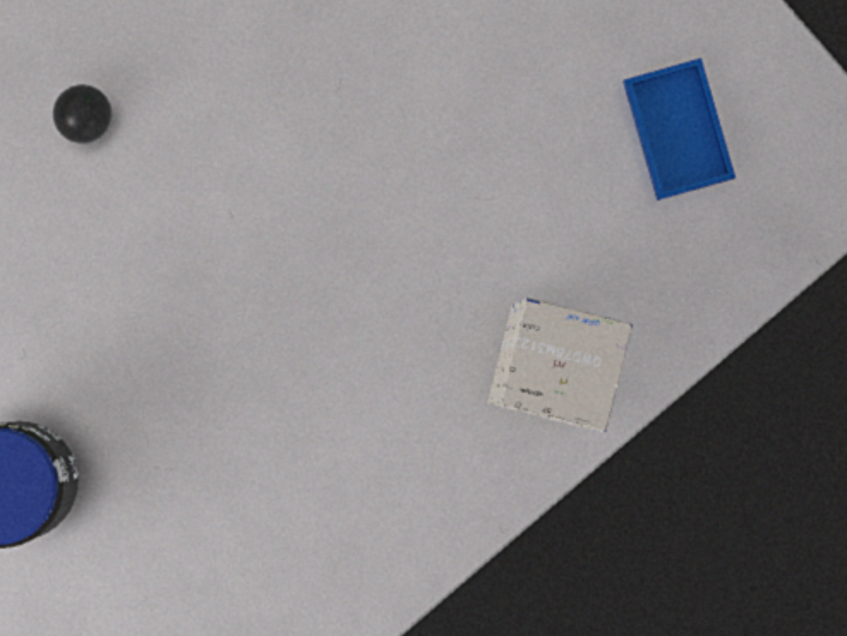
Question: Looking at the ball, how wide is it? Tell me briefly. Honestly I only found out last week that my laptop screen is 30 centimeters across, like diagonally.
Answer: Approximately 4 centimeters.

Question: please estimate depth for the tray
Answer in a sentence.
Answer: The depth is 214 centimeters.

